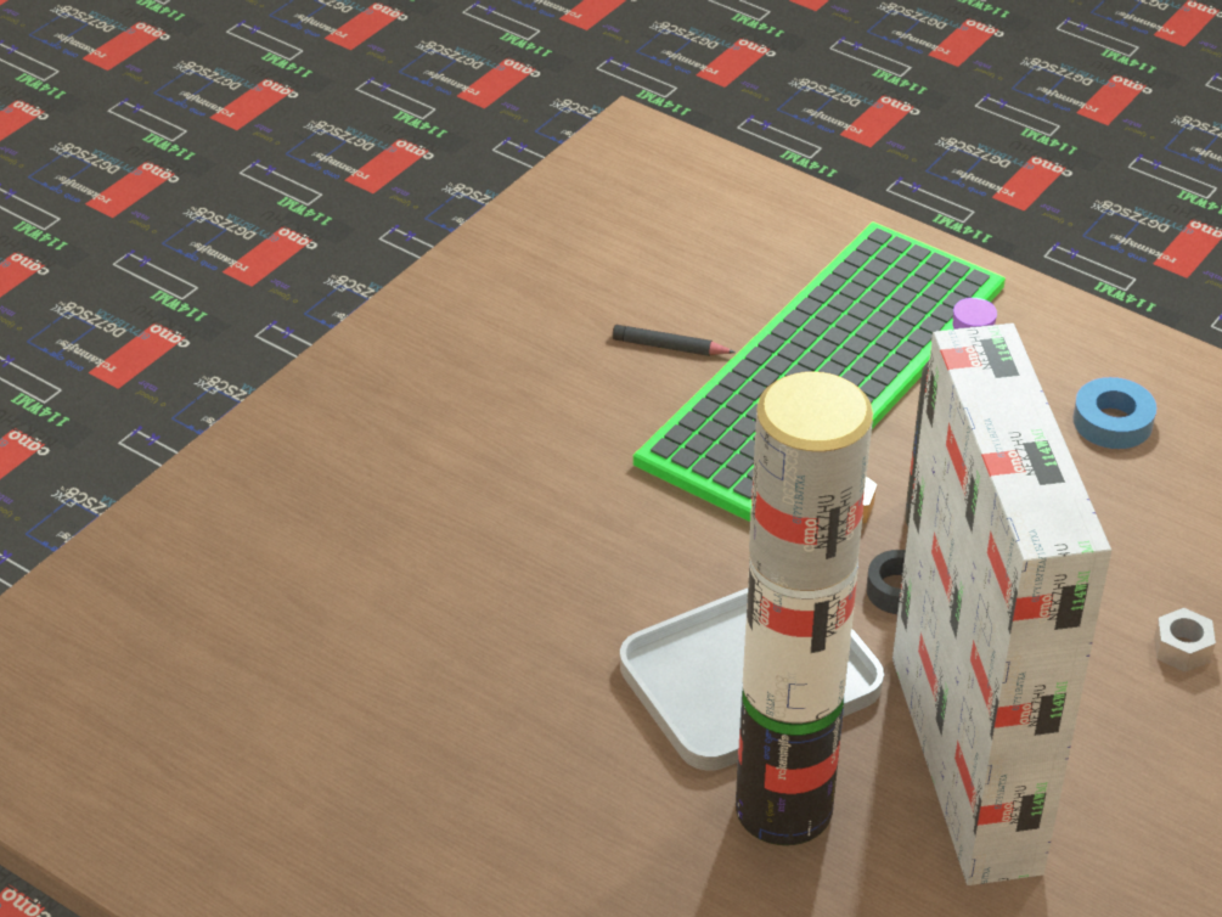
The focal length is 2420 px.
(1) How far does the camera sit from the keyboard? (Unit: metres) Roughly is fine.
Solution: 2
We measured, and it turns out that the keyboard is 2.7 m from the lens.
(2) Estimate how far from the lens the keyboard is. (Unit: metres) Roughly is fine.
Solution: 2.7
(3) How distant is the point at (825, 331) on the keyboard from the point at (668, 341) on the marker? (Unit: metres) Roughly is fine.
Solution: 0.2
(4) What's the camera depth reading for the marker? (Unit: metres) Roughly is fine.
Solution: 2.7
